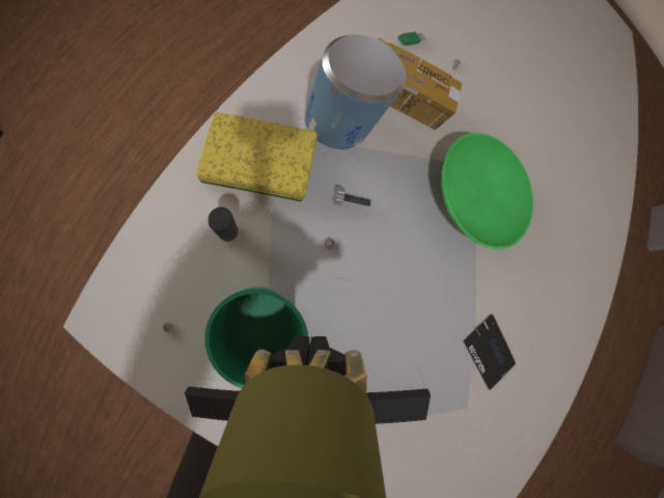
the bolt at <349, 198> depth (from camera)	32.9 cm
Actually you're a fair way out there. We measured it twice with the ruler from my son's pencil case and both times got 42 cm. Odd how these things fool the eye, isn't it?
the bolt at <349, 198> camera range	42 cm
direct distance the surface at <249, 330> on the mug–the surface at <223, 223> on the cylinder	14.2 cm
